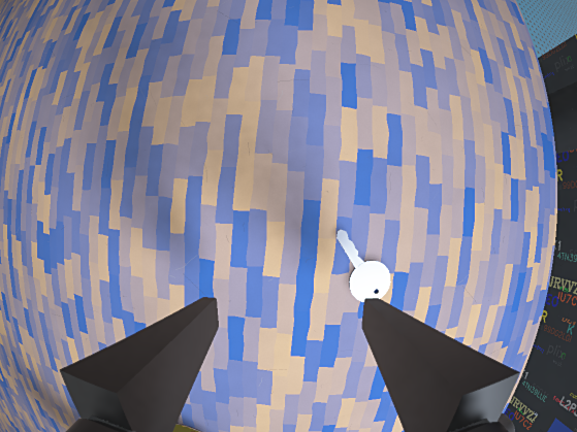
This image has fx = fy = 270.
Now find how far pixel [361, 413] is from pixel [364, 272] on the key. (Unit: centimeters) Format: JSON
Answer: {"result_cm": 13}
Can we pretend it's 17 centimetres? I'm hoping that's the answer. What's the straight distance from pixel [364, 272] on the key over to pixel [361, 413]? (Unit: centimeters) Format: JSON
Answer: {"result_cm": 13}
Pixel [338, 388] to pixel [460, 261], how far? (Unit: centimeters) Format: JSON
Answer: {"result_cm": 13}
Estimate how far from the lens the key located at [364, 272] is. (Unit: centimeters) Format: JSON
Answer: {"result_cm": 16}
